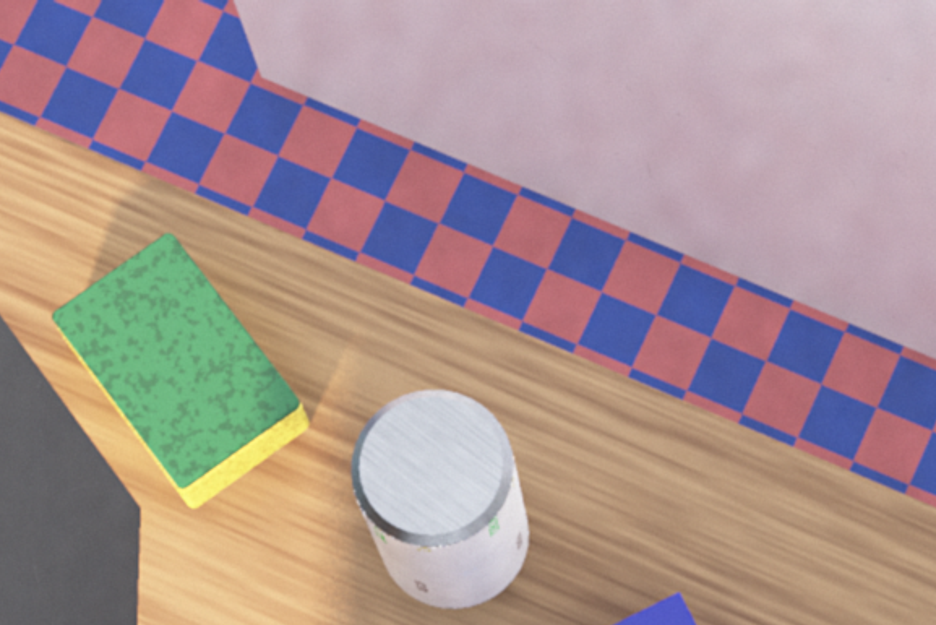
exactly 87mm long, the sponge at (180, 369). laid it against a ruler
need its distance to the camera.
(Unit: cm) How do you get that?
Real size ≈ 8.7 cm (as stated)
Edge pixels: (110, 273), (253, 464)
Size in pixels = sqrt((253 - 110)^2 + (464 - 273)^2) = 239 px
Focal length ≈ 2880 px
Distance = focal length * real size / size in pixels = 2880 * 8.7 / 239 = 104.8 cm
